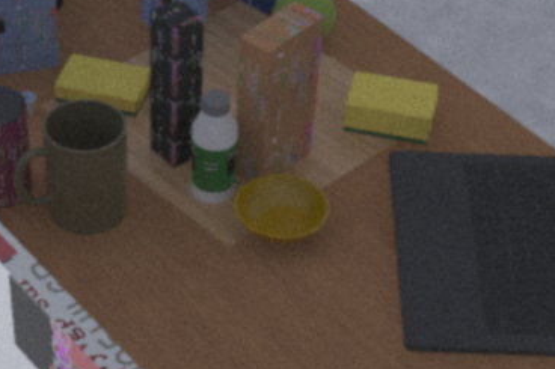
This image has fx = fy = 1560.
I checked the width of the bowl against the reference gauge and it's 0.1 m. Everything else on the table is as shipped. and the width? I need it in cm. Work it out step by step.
True size ≈ 10.0 cm (given)
Answer: 10.0 cm
